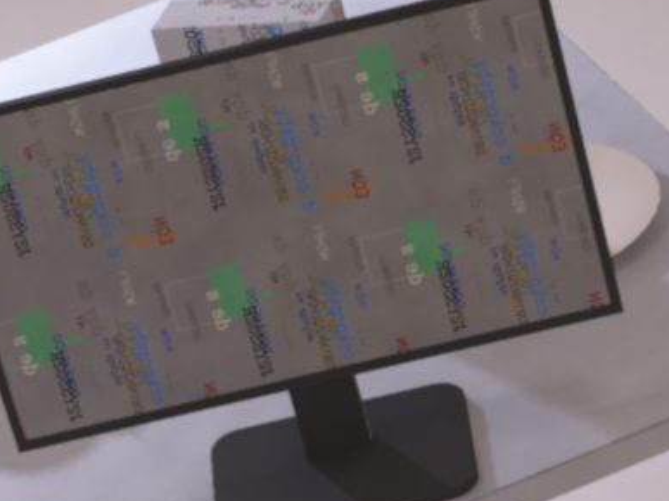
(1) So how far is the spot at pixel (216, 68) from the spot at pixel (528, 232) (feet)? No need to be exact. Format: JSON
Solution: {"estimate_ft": 1}
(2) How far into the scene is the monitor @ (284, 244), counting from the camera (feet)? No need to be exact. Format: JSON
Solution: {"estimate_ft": 12}
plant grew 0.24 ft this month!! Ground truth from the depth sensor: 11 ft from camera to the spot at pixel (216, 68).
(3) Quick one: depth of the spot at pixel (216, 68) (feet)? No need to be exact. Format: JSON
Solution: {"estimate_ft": 11}
